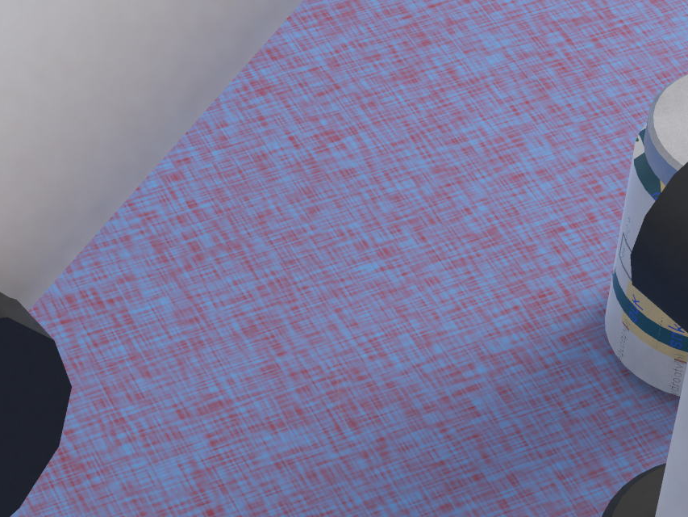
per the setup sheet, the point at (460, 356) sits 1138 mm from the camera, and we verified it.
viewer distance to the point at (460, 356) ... 1138 mm
